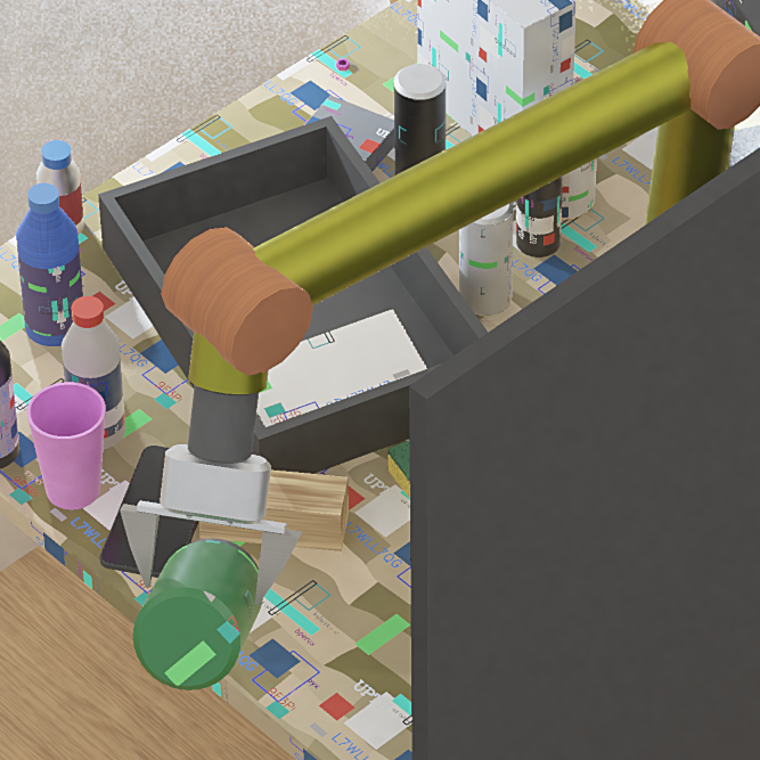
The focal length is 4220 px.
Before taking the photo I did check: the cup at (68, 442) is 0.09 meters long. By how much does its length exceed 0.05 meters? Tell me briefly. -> Going by the figure you gave, it's 0.04 meters.
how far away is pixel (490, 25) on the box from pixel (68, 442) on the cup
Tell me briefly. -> 0.48 meters
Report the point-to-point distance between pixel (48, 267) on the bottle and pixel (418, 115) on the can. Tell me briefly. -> I get 0.31 meters.
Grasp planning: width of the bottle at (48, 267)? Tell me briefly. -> 0.04 meters wide.
